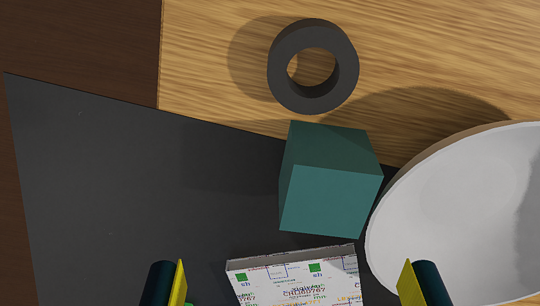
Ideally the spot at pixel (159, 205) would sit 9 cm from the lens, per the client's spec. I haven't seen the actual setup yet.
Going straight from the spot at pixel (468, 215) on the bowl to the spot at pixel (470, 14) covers 16 cm.
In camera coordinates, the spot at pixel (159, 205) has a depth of 30 cm.
